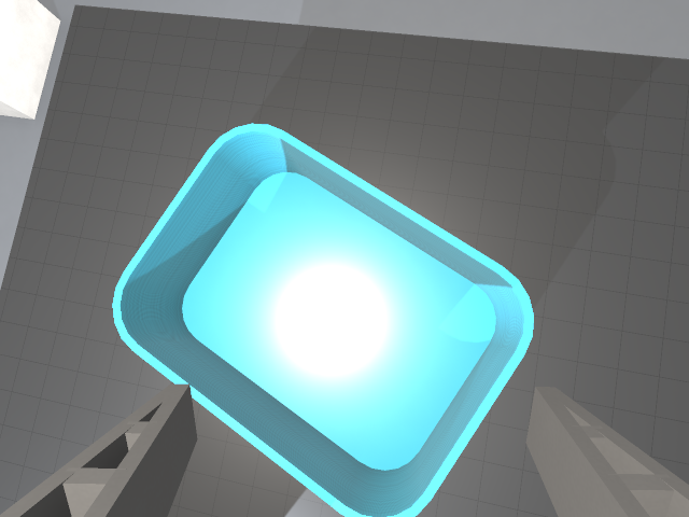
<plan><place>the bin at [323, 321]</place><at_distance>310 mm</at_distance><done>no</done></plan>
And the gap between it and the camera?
332 mm
